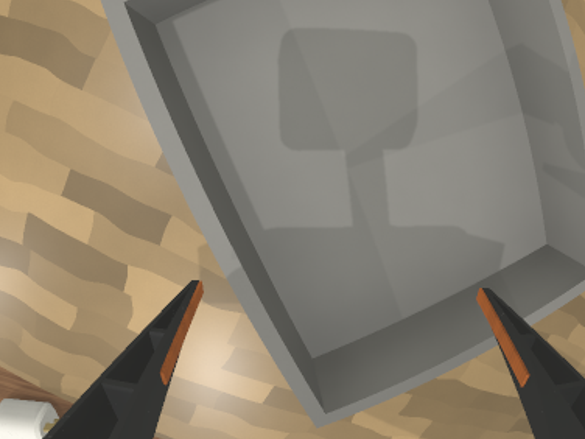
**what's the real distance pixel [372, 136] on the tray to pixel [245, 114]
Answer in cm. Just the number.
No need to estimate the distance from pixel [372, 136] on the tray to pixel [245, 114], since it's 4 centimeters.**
4

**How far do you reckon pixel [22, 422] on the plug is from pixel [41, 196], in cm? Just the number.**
9.8

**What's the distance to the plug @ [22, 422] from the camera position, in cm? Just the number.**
12.7

